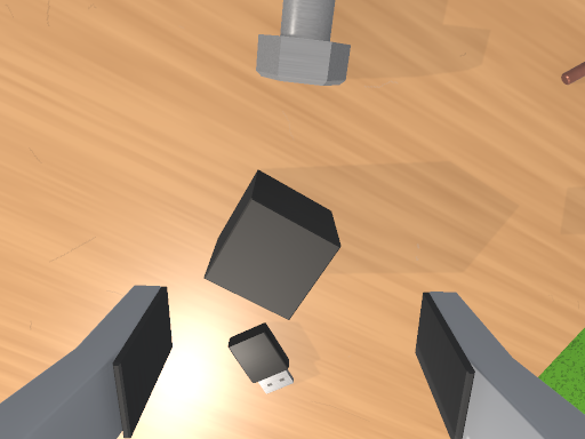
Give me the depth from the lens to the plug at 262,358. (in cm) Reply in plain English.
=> 18.4 centimetres.
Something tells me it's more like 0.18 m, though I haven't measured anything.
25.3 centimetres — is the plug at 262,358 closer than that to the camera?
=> yes
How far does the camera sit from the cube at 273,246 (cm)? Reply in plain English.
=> 13.6 centimetres, roughly.
